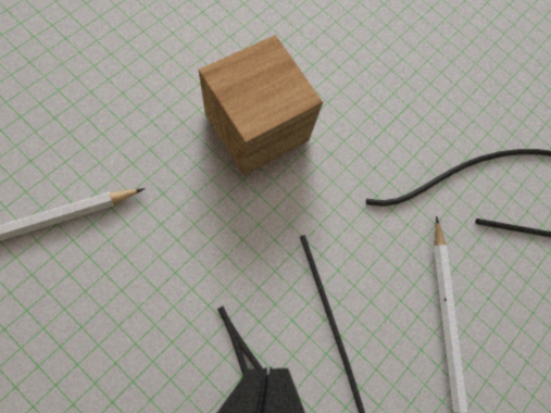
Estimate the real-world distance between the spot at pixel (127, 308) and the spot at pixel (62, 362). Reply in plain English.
Straight-line distance, the spot at pixel (127, 308) to the spot at pixel (62, 362): 3.8cm.
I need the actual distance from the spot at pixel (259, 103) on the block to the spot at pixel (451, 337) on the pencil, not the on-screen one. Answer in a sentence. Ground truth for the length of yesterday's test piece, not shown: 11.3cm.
Taking depth into account, the spot at pixel (259, 103) on the block and the spot at pixel (451, 337) on the pencil are 16.1cm apart.
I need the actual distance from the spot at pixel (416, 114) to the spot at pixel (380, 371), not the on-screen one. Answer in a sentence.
The spot at pixel (416, 114) and the spot at pixel (380, 371) are 16cm apart.
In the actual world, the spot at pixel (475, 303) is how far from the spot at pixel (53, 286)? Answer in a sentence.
In the real scene, the spot at pixel (475, 303) and the spot at pixel (53, 286) are separated by 23cm, point to point.
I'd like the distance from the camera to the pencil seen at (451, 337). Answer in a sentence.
Measured from the camera, the pencil seen at (451, 337) is 22.1cm away.
